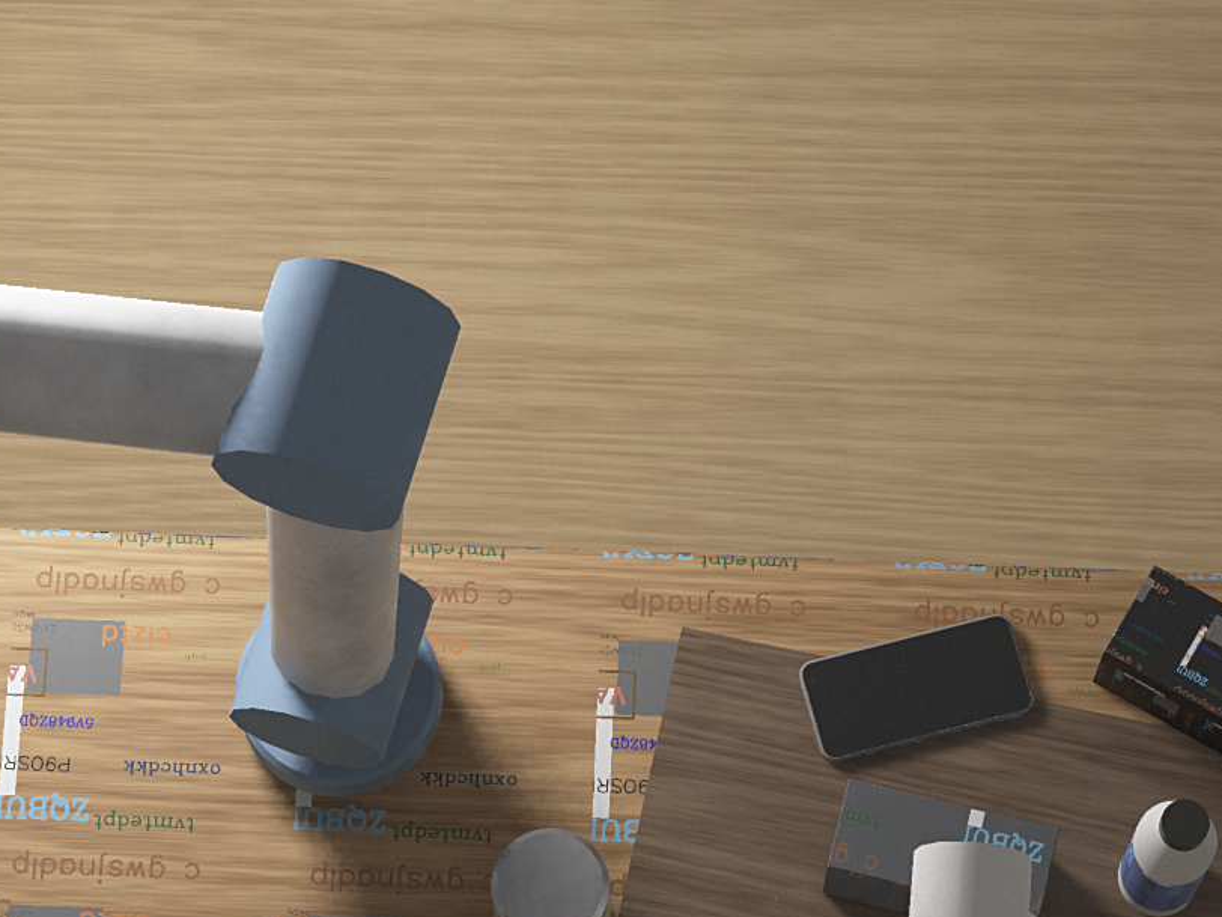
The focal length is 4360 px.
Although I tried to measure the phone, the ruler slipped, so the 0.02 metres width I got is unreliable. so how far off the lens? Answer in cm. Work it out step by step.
Actual size ≈ 6.9 cm
Opposite edges: (903, 637), (929, 738)
Size in the image = √((929 - 903)² + (738 - 637)²) = 104 px
Distance = focal length · actual size / size in the image = 4360 · 6.9 / 104 = 289.3 cm
